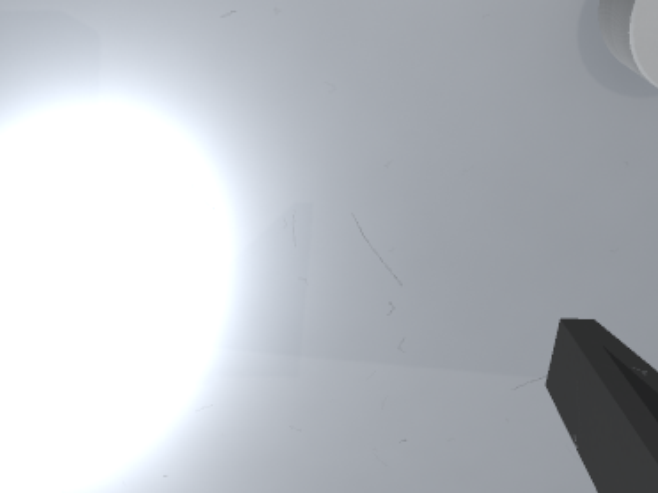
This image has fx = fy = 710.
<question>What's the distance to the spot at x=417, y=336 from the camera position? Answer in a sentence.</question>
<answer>The spot at x=417, y=336 is at a depth of 259mm.</answer>
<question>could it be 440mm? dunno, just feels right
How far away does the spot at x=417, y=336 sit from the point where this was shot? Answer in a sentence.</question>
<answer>The range from the camera to the spot at x=417, y=336 is 259mm.</answer>
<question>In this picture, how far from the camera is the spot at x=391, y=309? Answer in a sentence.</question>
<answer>Measured from the camera, the spot at x=391, y=309 is 252mm away.</answer>
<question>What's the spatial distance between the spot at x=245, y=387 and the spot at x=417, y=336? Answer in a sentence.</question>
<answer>A straight line from the spot at x=245, y=387 to the spot at x=417, y=336 would be 67mm long.</answer>
